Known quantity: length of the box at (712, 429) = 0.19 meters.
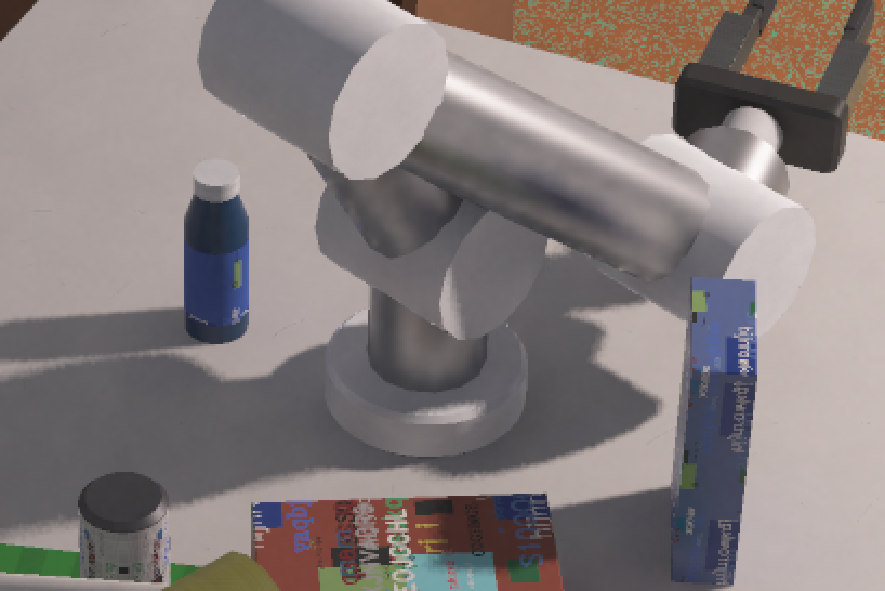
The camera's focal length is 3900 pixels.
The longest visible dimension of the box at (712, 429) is 0.19 meters.
